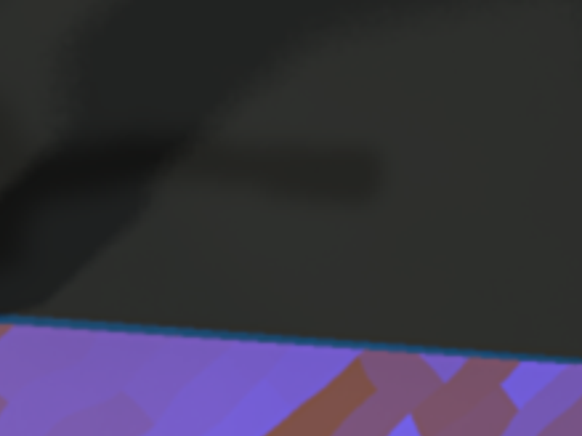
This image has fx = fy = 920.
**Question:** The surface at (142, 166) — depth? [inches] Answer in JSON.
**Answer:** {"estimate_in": 5}

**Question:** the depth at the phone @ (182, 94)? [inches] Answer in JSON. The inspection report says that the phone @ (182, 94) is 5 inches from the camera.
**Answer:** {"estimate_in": 5}

